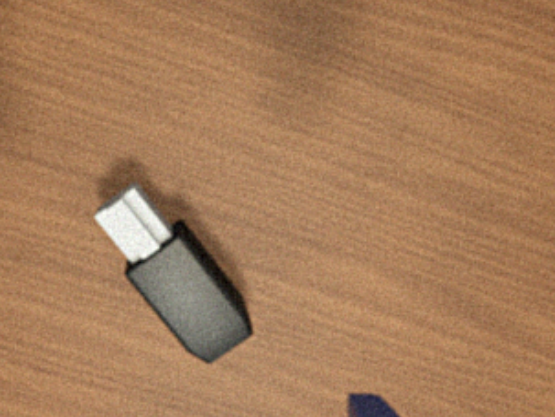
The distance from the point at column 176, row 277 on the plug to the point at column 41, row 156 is 2 inches.
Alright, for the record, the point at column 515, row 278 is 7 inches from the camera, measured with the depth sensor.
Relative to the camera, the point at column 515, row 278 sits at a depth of 7 inches.
